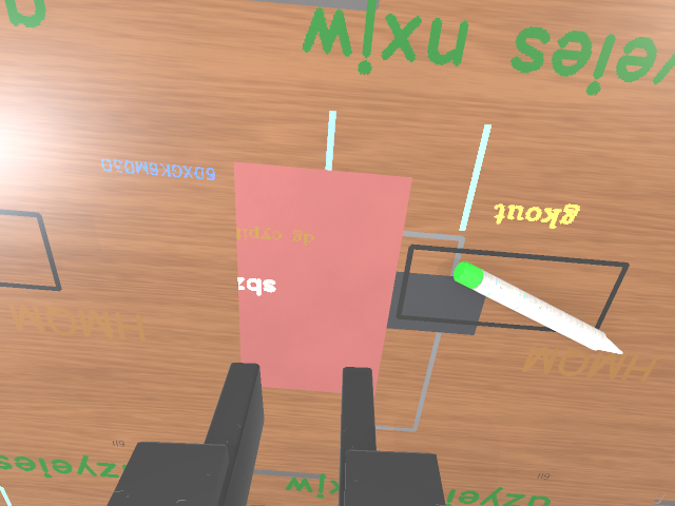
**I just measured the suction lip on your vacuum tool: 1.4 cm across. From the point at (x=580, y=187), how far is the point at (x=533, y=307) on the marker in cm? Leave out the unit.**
6.8

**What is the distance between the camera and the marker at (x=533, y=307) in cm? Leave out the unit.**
24.2

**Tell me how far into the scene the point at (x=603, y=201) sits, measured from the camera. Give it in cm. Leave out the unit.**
22.3

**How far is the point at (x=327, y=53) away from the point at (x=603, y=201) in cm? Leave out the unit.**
15.5

